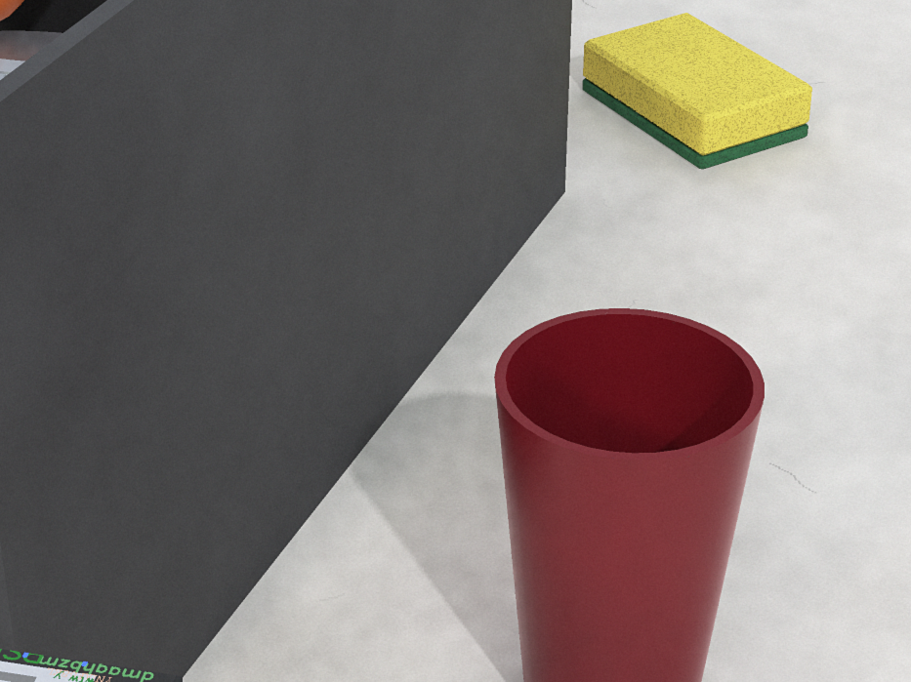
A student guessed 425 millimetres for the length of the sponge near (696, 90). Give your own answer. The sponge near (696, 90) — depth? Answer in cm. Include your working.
Actual size: about 9.6 cm
Edge pixels: (601, 36), (784, 144)
Apparent size = sqrt((784 - 601)^2 + (144 - 36)^2) = 212 px
Focal length: about 2140 px
Depth = focal length * actual size / apparent size = 2140 * 9.6 / 212 = 96.9 cm
